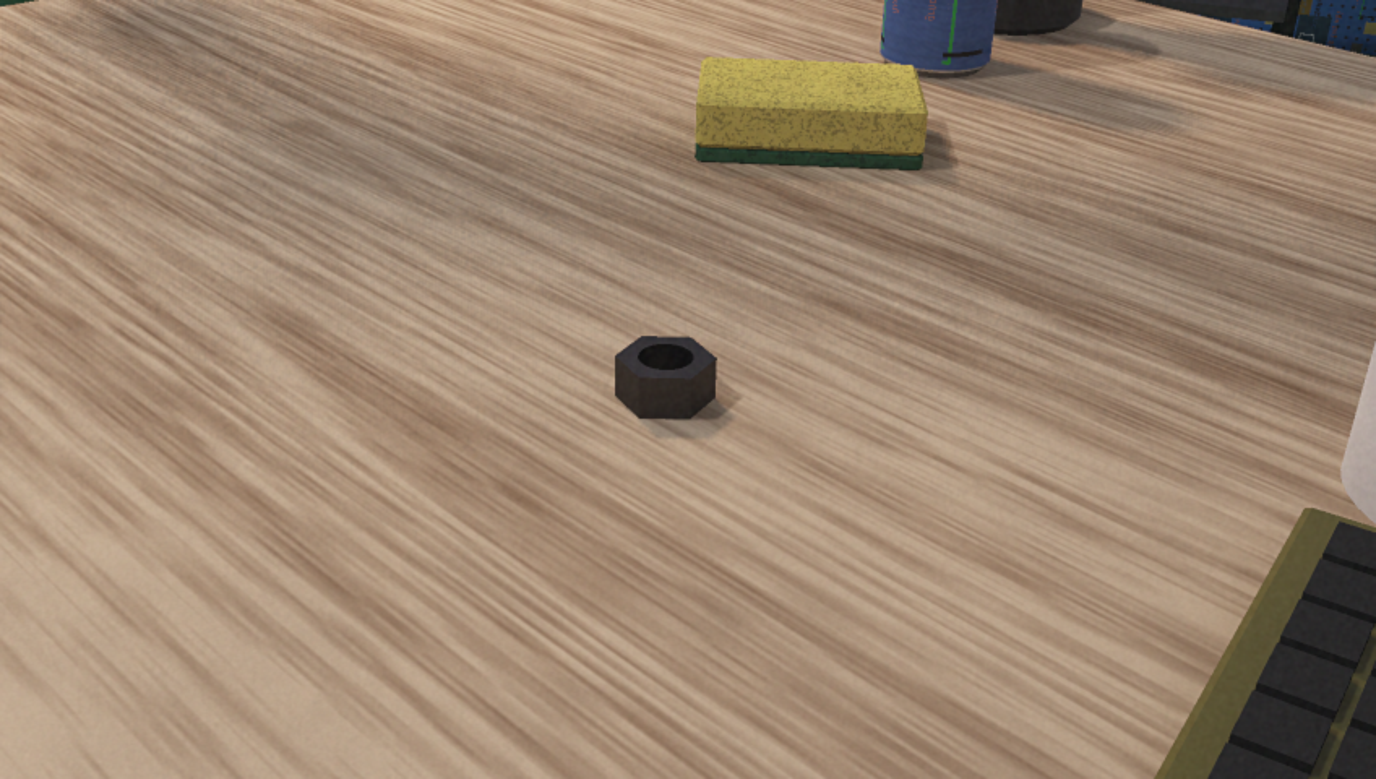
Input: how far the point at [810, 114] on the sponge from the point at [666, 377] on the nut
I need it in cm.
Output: around 21.1 cm
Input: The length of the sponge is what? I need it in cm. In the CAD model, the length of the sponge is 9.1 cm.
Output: 9.1 cm
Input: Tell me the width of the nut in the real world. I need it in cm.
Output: around 2.8 cm
